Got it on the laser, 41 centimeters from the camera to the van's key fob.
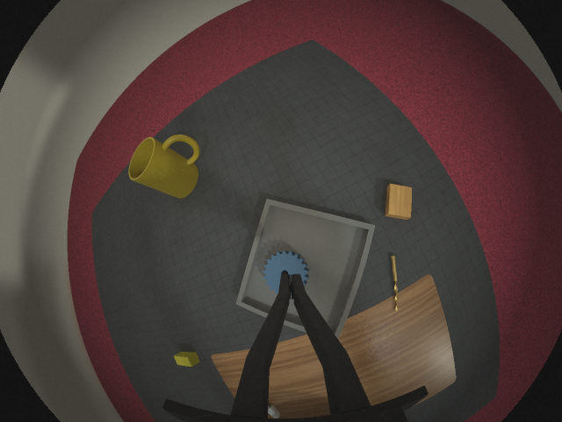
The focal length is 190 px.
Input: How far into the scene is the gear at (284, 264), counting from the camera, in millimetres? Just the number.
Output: 205
